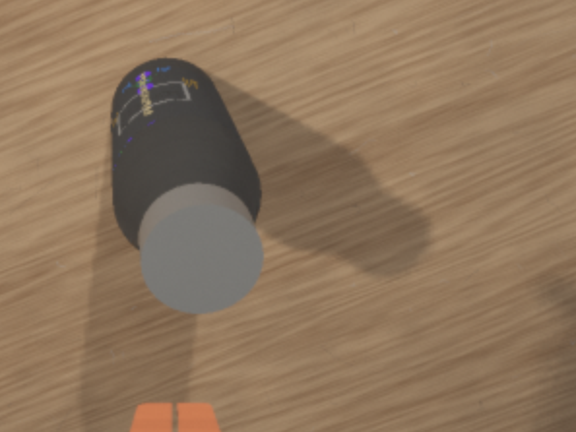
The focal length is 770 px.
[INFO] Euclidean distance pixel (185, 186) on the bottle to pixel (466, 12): 6 inches.
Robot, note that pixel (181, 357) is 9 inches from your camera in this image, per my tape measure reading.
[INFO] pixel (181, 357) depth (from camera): 9 inches.
